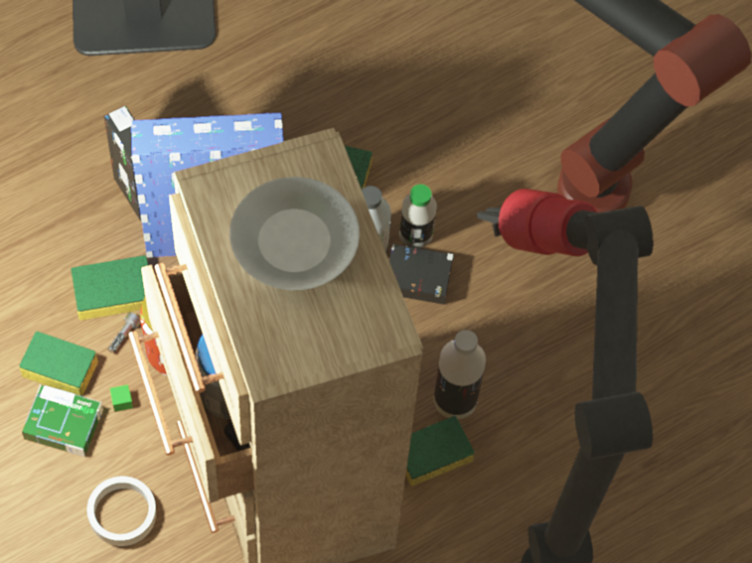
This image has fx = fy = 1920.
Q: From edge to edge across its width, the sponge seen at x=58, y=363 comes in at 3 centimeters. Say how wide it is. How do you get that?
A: True size: about 3.0 cm (given)
There's nothing to calculate: the width is 3.0 cm.
